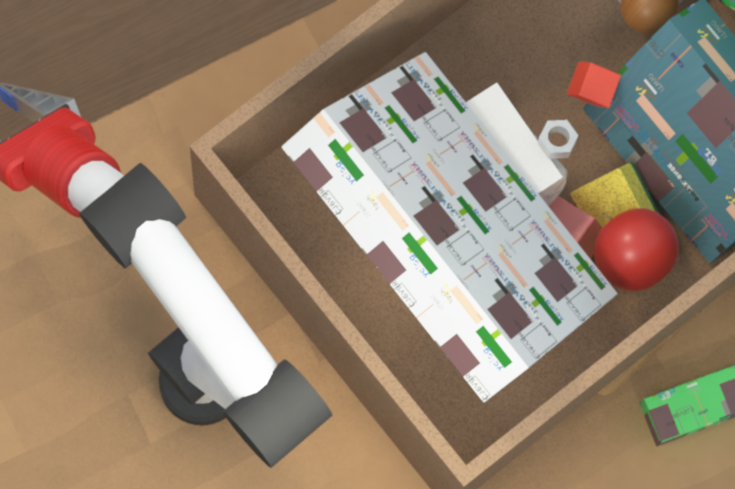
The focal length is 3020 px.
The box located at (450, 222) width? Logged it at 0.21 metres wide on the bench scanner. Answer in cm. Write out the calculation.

Actual size = 21.0 cm (as stated)
Answer: 21.0 cm
